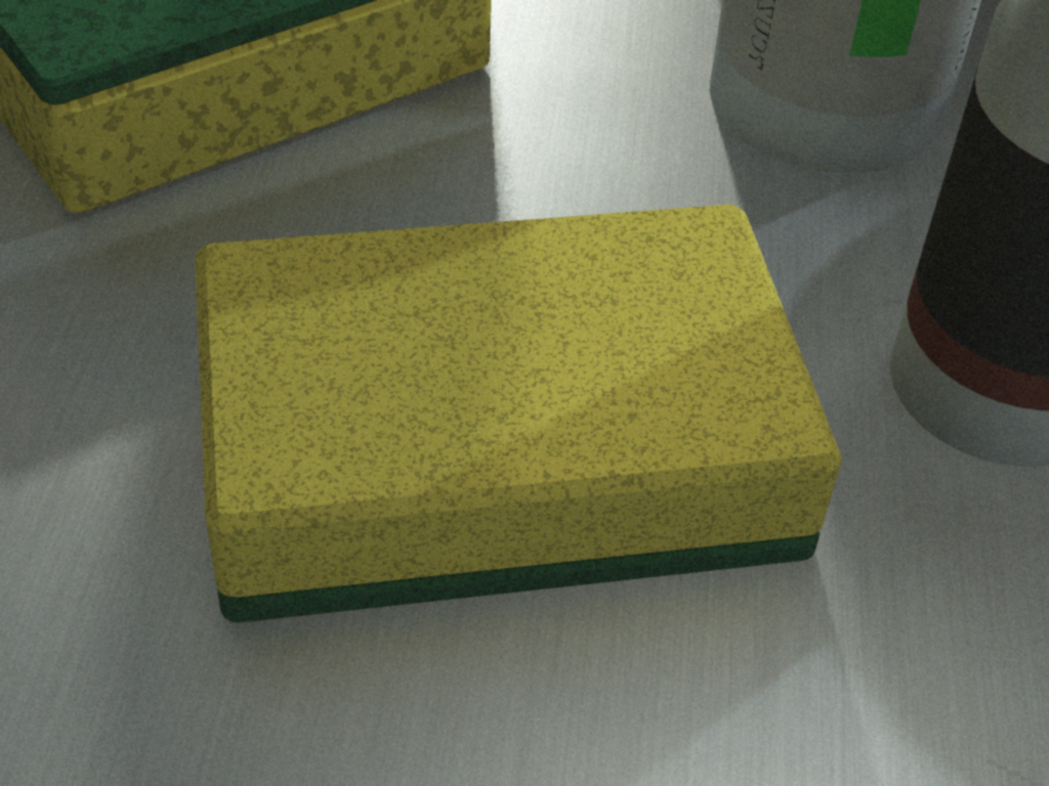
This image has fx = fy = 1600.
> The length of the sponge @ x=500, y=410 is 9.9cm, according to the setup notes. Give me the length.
9.9cm.
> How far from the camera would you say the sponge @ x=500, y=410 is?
Approx. 25.6cm.
